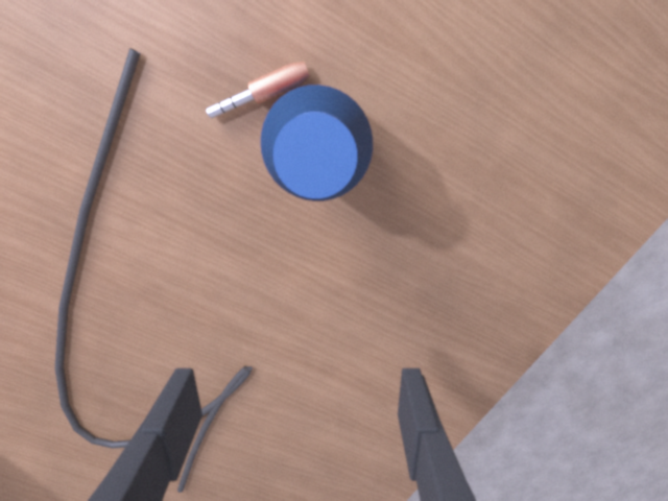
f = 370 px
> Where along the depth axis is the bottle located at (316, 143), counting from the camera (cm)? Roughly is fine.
13
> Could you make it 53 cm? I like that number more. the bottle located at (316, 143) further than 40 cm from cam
no
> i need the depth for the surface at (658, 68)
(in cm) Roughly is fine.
22
